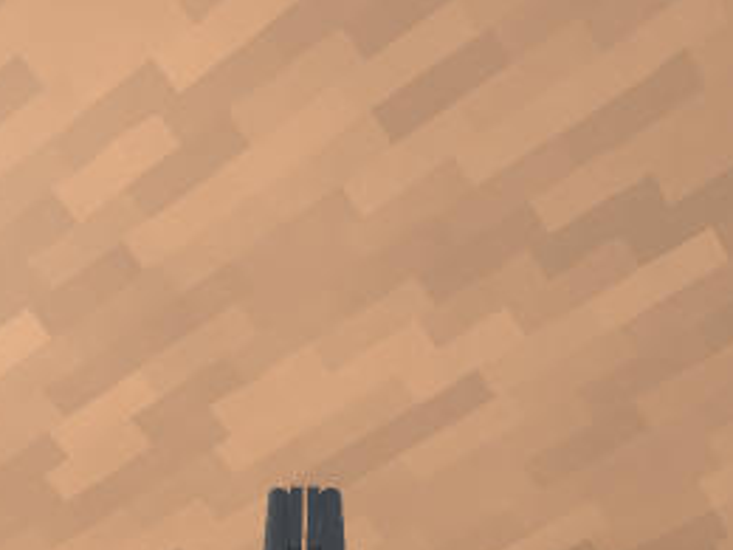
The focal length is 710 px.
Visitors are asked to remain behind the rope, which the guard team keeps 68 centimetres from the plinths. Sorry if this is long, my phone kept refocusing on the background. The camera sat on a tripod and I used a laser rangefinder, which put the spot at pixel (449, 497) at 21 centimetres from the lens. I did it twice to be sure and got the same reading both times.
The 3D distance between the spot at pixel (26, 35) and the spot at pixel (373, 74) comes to 9 centimetres.
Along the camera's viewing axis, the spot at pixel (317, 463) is 21 centimetres out.
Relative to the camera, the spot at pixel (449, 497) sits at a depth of 21 centimetres.
